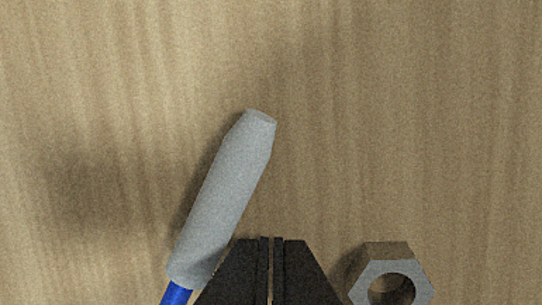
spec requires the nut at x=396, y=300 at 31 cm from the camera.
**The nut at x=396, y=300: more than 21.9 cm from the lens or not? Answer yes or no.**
no

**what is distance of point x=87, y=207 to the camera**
11.1 cm

